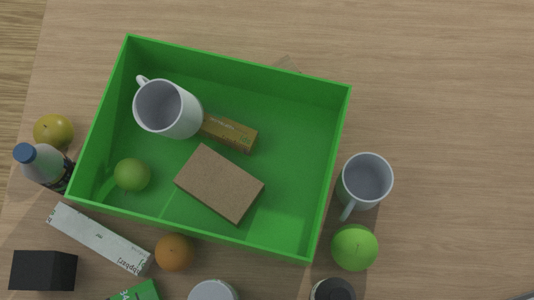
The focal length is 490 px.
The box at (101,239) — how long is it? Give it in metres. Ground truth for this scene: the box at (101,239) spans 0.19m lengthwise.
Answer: 0.19
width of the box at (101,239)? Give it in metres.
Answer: 0.04
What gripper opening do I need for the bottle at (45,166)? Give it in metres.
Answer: 0.06
